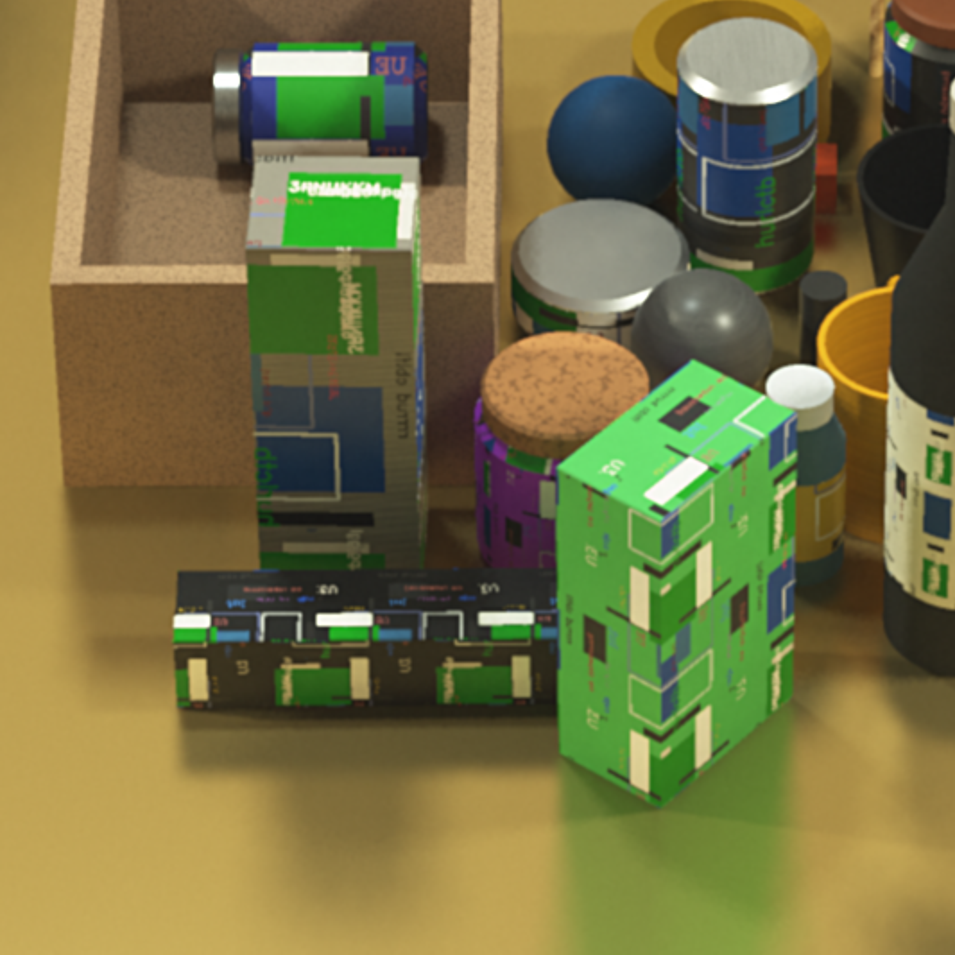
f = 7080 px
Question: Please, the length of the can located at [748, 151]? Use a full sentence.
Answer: The longest visible dimension of the can located at [748, 151] is 0.13 m.

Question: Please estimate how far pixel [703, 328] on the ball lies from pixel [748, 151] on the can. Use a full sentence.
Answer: The straight-line distance between pixel [703, 328] on the ball and pixel [748, 151] on the can is 0.1 m.

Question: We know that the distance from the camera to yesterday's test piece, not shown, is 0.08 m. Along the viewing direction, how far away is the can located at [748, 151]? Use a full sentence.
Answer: Along the camera's viewing axis, the can located at [748, 151] is 3.32 m out.

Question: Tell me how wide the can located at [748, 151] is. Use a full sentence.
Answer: The span of the can located at [748, 151] from edge to edge is 0.06 m.

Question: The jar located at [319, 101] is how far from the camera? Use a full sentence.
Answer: The scene depth at the jar located at [319, 101] is 3.41 m.

